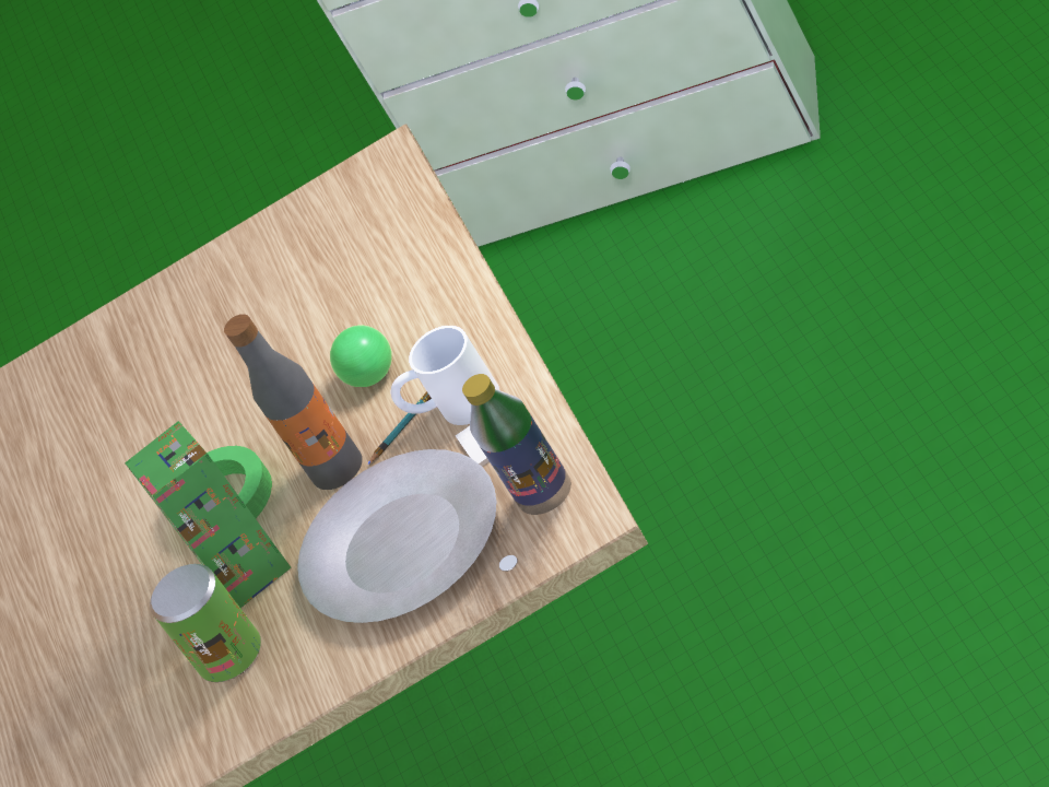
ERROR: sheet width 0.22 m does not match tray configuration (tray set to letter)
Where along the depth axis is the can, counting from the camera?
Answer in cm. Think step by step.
True size ≈ 12.7 cm
Endpoints: (167, 574), (243, 673)
Size in pixels = √((243 − 167)² + (673 − 574)²) = 125 px
Focal length ≈ 3460 px
Depth = focal length × true size ÷ size in pixels = 3460 × 12.7 ÷ 125 = 351.5 cm
